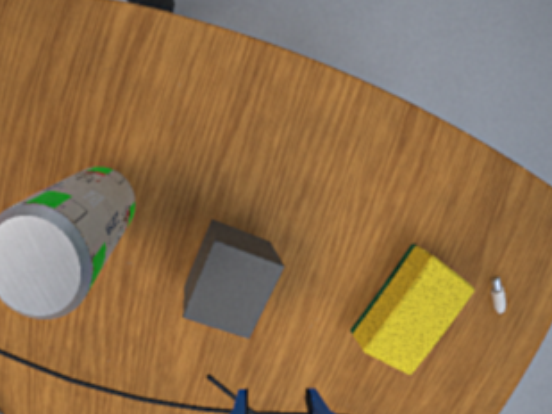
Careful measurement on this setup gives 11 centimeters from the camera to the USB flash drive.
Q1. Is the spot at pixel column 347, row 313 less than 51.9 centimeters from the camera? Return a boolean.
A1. true

